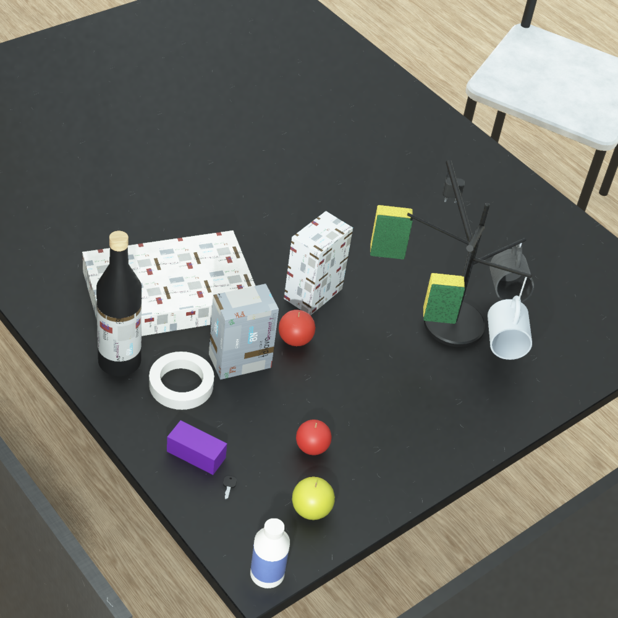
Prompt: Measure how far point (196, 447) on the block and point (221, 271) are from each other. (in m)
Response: Somewhere around 0.41 m.

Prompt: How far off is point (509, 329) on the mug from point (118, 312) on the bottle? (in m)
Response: About 0.69 m, straight-line.

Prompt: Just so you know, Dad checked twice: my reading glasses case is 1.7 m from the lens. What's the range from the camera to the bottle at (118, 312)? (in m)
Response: It's roughly 2.07 m from the lens.

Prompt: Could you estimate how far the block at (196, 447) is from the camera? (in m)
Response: 2.05 m, roughly.

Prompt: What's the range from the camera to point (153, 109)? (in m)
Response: About 2.72 m.

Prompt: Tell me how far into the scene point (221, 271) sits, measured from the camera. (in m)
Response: It's 2.32 m away.

